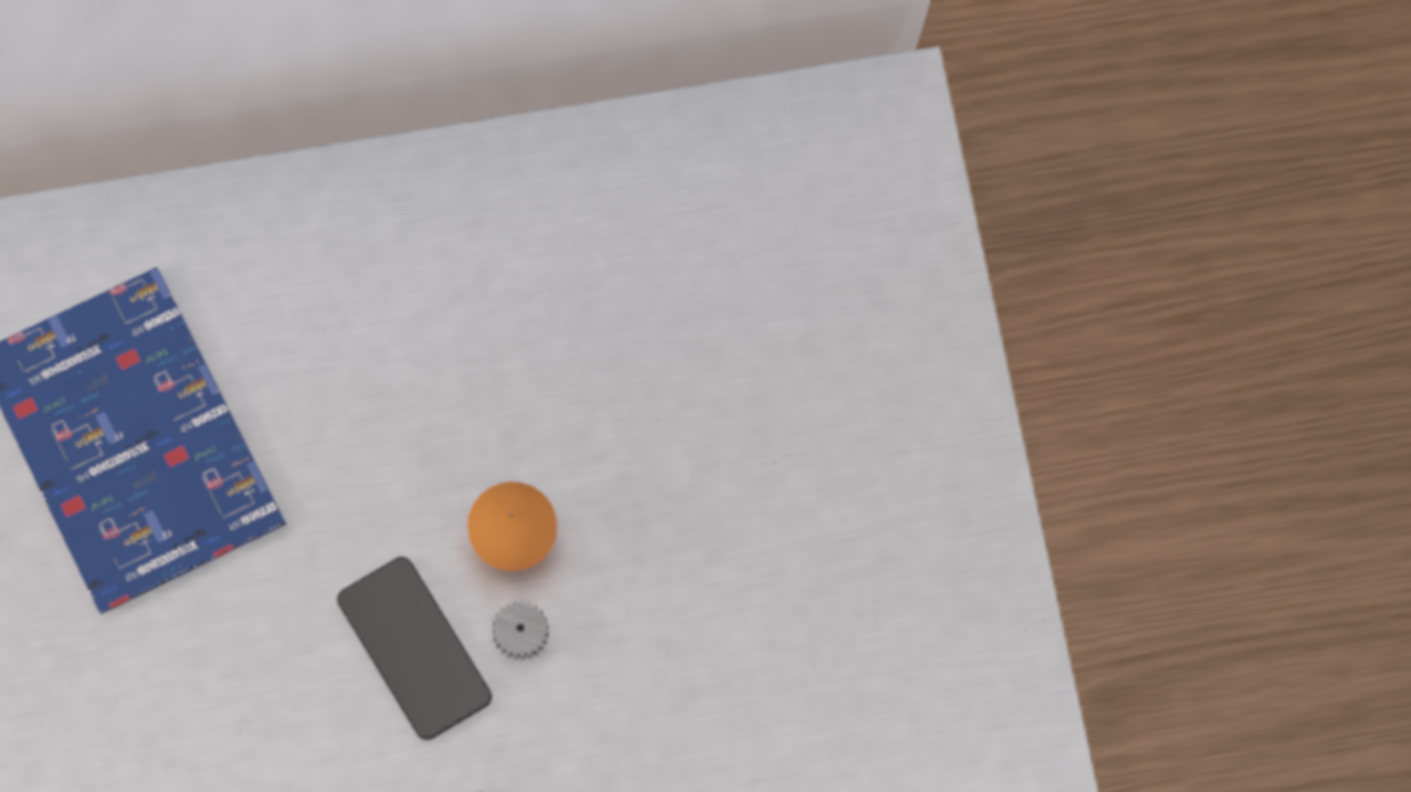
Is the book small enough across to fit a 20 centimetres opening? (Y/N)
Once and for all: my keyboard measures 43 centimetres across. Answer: Y
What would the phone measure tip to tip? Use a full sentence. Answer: The overall length of the phone works out to 14 centimetres.
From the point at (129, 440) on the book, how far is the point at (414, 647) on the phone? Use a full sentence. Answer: The Euclidean distance from the point at (129, 440) on the book to the point at (414, 647) on the phone measures 29 centimetres.
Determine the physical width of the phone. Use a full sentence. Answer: The phone has a width of 7 centimetres.
